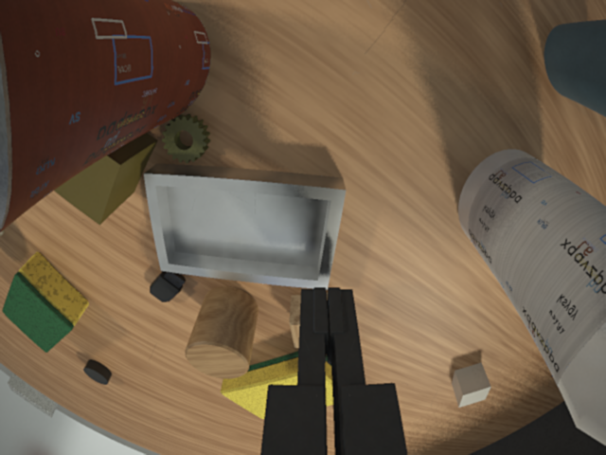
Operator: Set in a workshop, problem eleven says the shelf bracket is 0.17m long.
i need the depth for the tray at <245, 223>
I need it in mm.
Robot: About 173 millimeters.
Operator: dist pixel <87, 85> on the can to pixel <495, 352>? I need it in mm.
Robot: About 352 millimeters.
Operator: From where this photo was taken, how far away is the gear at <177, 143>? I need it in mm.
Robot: About 146 millimeters.
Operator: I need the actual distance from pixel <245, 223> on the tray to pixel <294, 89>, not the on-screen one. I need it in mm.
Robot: About 79 millimeters.
